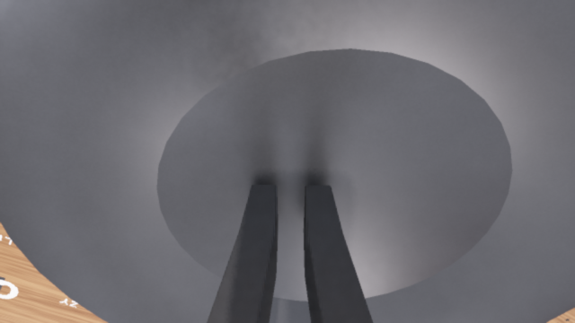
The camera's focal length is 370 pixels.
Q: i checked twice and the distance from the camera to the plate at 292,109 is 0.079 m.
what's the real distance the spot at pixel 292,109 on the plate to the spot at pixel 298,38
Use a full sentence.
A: The spot at pixel 292,109 on the plate and the spot at pixel 298,38 are 0.016 m apart.
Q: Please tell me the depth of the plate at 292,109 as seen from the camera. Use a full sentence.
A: Seen from the camera, the plate at 292,109 lies at a depth of 0.079 m.
